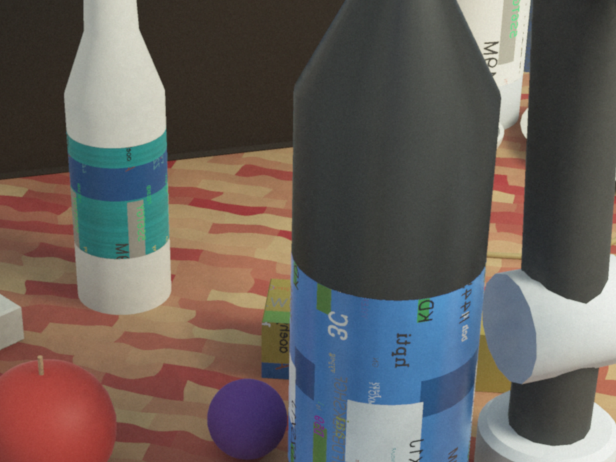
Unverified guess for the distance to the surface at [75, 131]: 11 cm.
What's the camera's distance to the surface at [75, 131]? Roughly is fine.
82 cm.
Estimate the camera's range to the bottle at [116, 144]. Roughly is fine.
81 cm.
